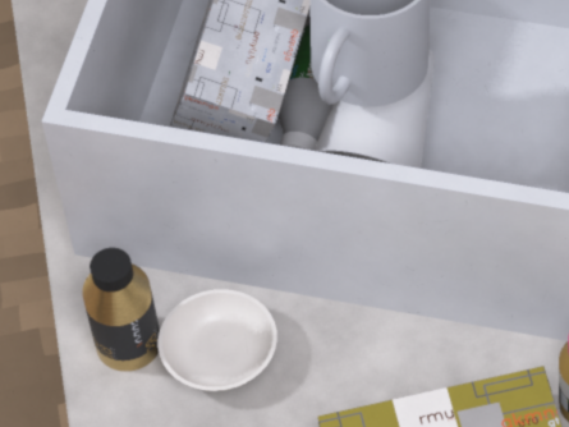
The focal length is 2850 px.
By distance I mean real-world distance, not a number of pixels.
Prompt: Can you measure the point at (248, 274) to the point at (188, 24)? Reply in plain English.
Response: The direct distance between the point at (248, 274) and the point at (188, 24) works out to 0.26 m.

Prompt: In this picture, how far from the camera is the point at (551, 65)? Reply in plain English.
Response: The point at (551, 65) has a depth from the camera of 2.24 m.

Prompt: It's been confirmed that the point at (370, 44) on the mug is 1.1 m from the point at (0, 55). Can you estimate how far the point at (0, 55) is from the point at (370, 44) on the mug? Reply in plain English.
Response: Going straight from the point at (370, 44) on the mug to the point at (0, 55) covers 1.1 m.

